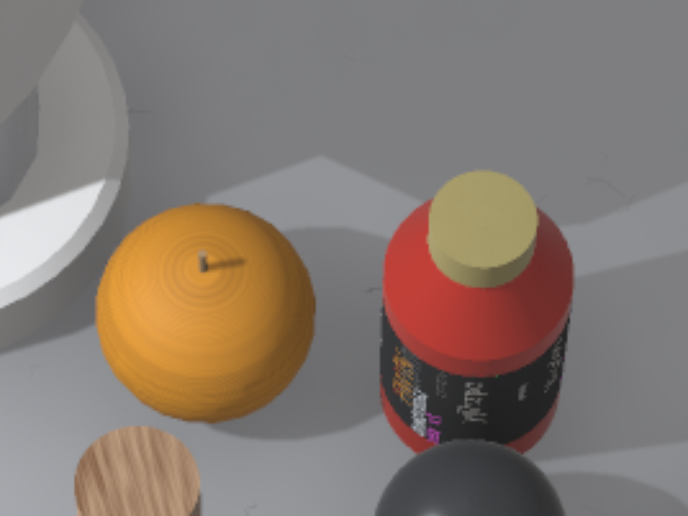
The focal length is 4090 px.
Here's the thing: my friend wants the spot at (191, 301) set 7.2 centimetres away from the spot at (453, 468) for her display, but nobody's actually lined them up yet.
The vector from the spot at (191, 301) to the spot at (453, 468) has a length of 9 centimetres.
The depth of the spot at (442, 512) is 115.5 centimetres.
